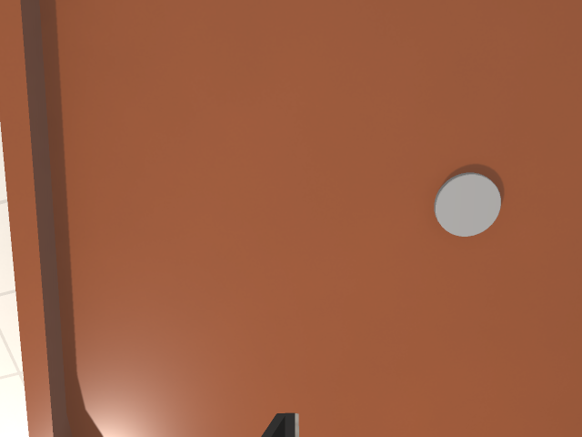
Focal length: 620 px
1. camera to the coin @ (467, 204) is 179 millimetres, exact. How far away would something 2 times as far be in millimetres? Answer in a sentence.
Going by the figure you gave, it's 358 millimetres.
